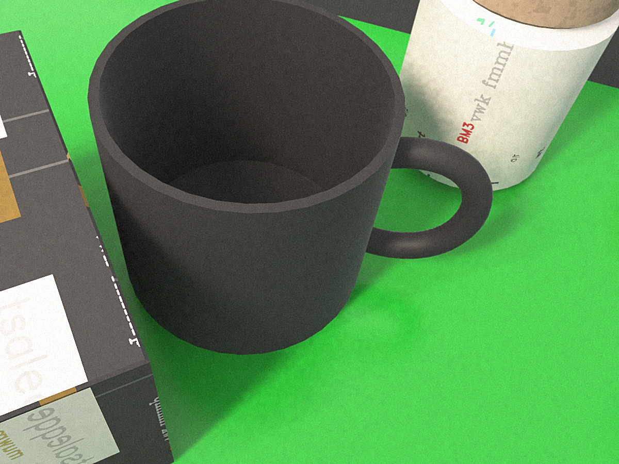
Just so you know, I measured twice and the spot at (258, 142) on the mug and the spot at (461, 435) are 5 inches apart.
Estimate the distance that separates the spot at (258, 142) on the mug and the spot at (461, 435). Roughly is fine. 5 inches
